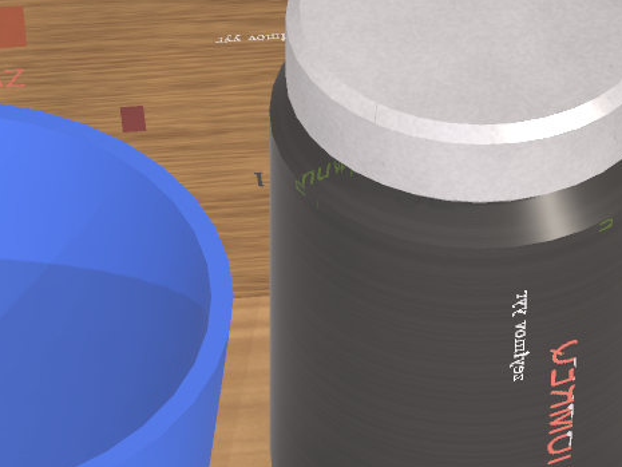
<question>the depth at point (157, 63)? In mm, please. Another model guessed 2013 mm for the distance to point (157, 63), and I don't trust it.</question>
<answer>approx. 2041 mm</answer>
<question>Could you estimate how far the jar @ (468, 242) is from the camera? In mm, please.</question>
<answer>approx. 694 mm</answer>
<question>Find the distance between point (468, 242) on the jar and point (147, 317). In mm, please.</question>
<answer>approx. 52 mm</answer>
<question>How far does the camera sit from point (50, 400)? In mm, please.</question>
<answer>approx. 696 mm</answer>
